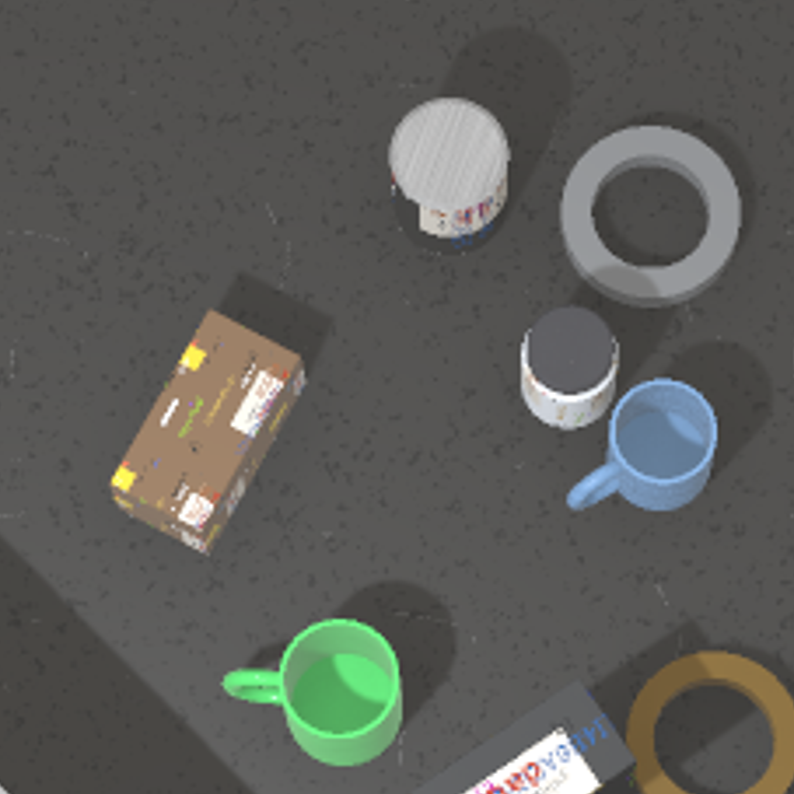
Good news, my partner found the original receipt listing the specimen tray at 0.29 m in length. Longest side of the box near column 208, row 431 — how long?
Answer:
0.14 m.
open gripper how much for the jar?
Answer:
0.06 m.
